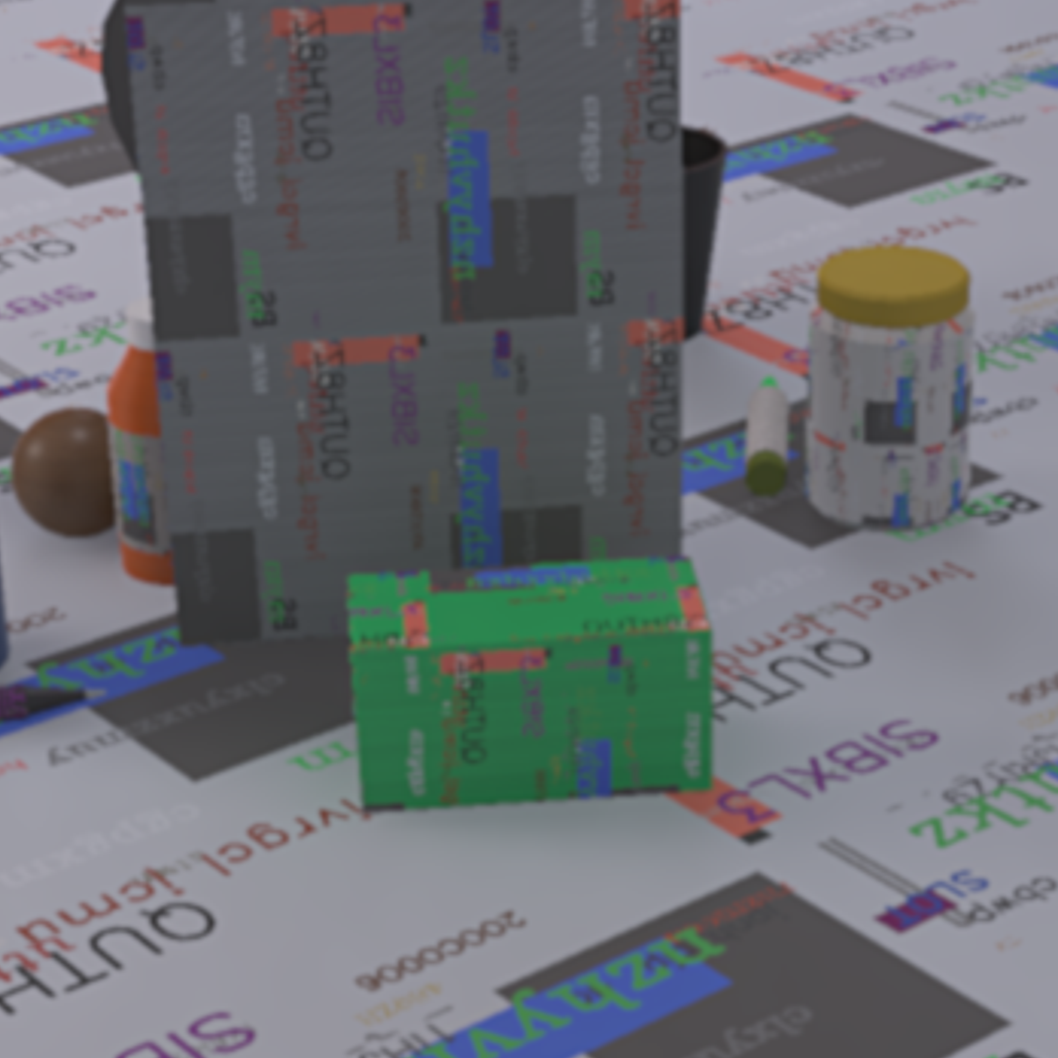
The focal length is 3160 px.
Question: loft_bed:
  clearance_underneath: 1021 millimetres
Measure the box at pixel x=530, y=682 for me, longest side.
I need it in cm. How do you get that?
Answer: Depth: about 114.4 cm
Edges: (353, 694), (708, 672)
Span in pixels = sqrt((708 - 353)^2 + (694 - 672)^2) = 356 px
Physical span = depth * span in pixels / focal length = 114.4 * 356 / 3160 = 12.9 cm
